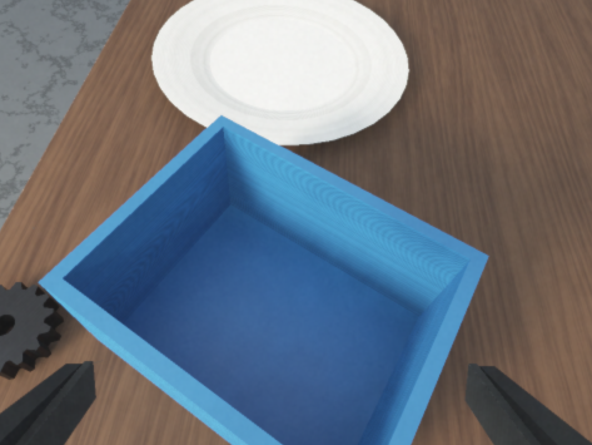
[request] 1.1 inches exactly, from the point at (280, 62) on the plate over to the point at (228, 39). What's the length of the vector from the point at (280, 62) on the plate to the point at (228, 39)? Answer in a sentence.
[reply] The direct distance between the point at (280, 62) on the plate and the point at (228, 39) works out to 1.1 inches.
